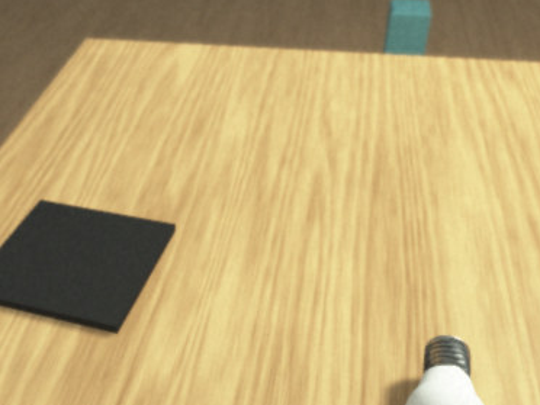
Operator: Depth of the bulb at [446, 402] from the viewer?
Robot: Somewhere near 216 millimetres.
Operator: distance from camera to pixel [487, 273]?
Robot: Maybe 299 millimetres.
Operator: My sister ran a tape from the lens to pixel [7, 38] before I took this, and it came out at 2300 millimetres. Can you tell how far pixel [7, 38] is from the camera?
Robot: That's given as 2300 millimetres.
